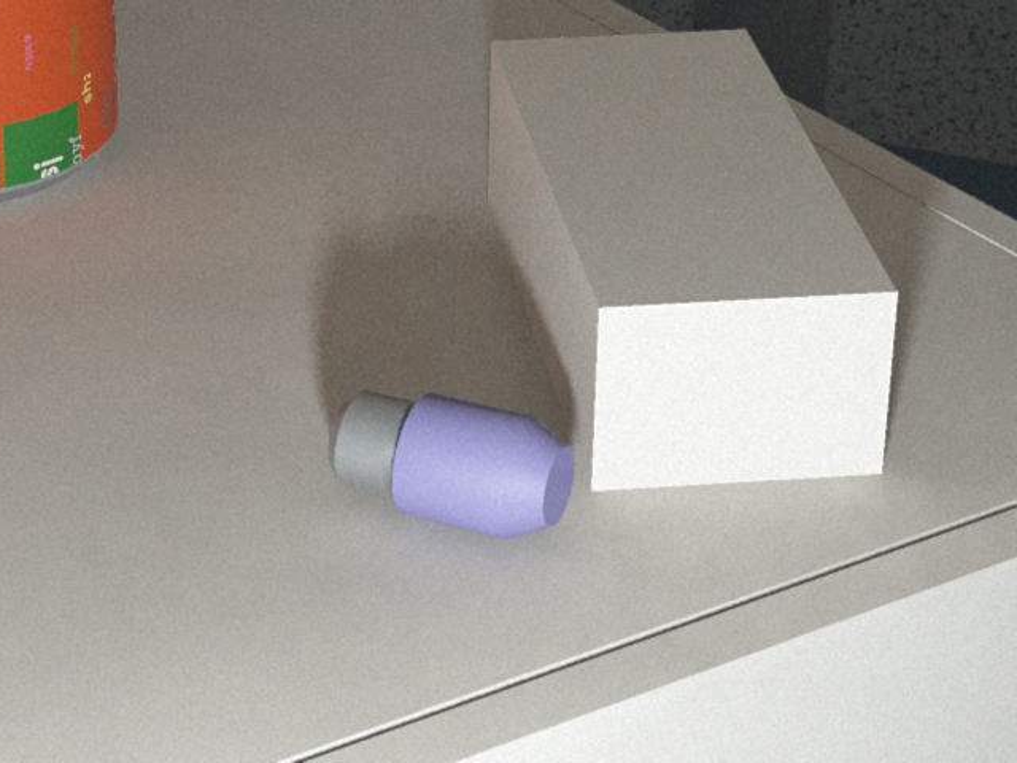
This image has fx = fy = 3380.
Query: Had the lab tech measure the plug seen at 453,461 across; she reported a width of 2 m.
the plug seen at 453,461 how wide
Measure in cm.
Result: Roughly 2 cm. The 2 m figure must have the wrong number or unit.
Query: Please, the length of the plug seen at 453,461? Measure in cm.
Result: That's around 4.1 cm.
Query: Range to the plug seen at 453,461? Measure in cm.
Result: Looks like 54.9 cm.
